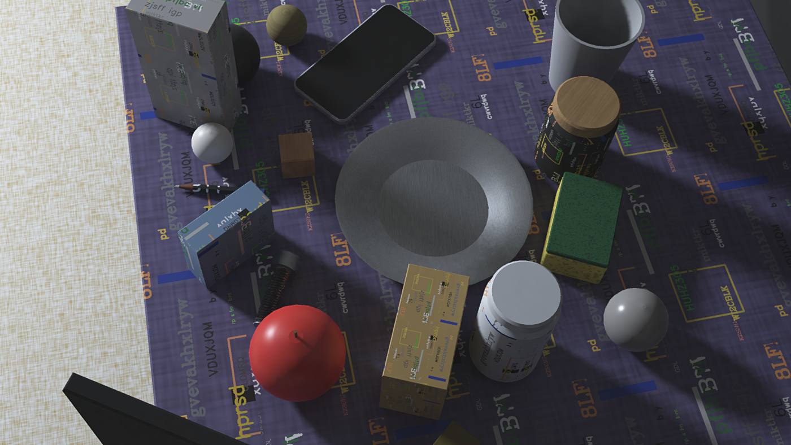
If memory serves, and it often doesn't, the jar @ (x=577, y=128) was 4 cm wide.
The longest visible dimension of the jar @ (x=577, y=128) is 10 cm.
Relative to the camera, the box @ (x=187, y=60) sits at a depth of 89 cm.
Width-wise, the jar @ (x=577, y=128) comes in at 6 cm.
